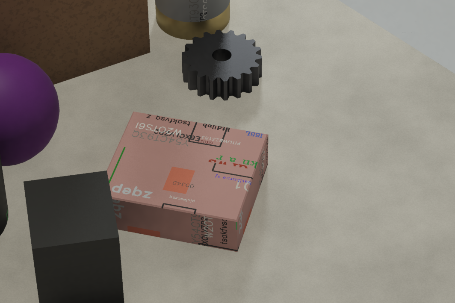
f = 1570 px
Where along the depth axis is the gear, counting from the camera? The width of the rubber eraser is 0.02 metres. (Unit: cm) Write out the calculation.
Physical span ≈ 5.0 cm
Opposite edges: (182, 65), (261, 65)
Apparent span = 261 − 182 = 79 px
Depth = focal length × physical span / apparent span = 1570 × 5.0 / 79 = 99.4 cm
